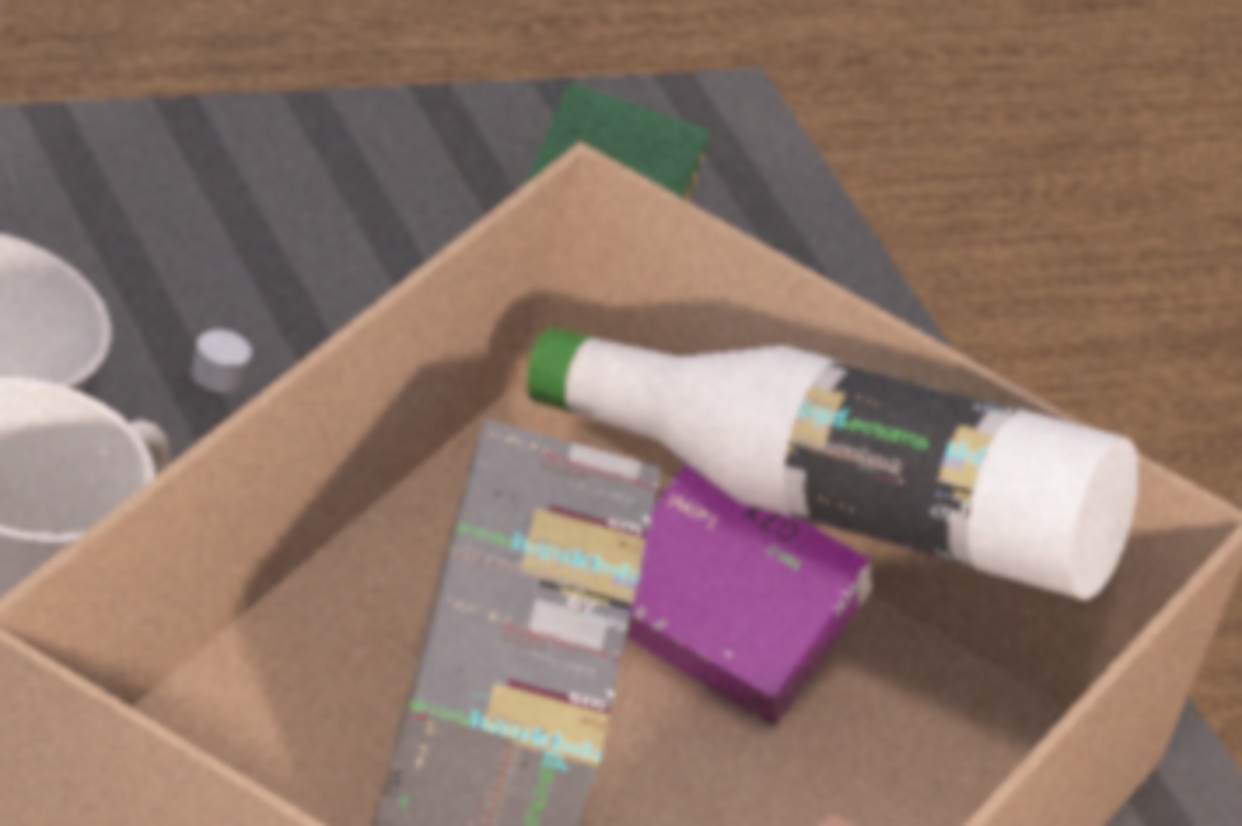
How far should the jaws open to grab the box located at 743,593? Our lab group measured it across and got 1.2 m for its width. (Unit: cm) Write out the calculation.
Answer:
1.2 m can't be right, so I'll go by the picture.
Depth ≈ 205.5 cm
Opposite edges: (645, 541), (828, 645)
Size in the image = √((828 - 645)² + (645 - 541)²) = 210 px
Focal length ≈ 5540 px
Actual size = depth · size in the image / focal length = 205.5 · 210 / 5540 = 7.8 cm
